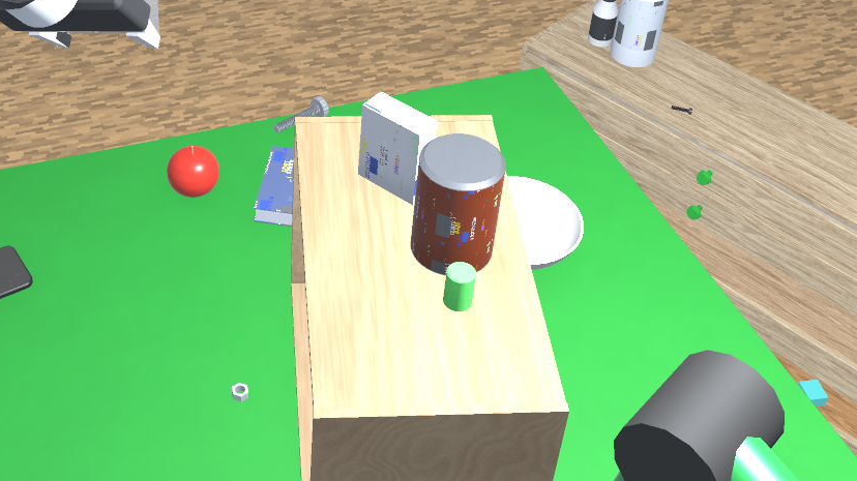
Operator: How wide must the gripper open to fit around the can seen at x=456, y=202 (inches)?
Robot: 2.8
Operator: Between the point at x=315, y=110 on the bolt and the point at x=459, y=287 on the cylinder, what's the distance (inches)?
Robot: 24.6
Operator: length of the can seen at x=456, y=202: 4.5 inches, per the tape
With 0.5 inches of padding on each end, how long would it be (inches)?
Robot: 5.5
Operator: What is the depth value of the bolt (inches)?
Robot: 65.2
